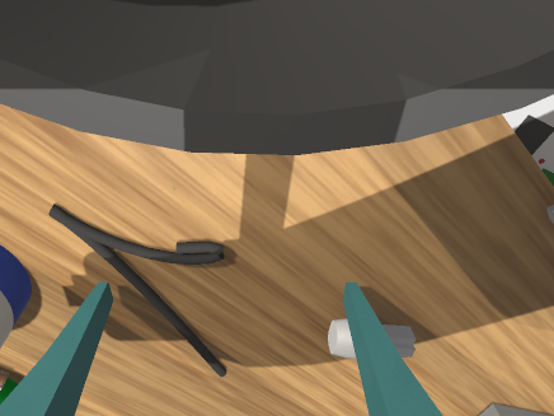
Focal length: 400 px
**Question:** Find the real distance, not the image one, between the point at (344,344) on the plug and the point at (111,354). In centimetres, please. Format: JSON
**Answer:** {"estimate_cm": 10.4}

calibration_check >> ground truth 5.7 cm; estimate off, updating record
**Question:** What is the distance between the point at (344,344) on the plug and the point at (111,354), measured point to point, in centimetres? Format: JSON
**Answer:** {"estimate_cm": 5.7}

